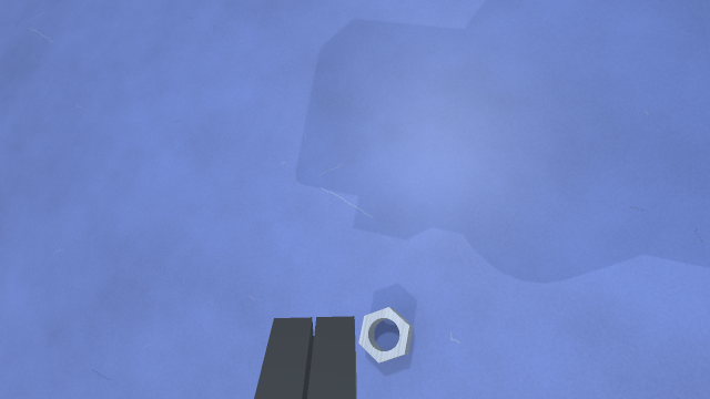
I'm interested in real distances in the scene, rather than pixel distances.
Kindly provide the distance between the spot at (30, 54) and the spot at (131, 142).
10 cm
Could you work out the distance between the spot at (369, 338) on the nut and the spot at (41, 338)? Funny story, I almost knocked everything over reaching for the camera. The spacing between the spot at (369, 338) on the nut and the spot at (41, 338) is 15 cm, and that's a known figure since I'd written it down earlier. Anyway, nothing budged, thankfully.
15 cm
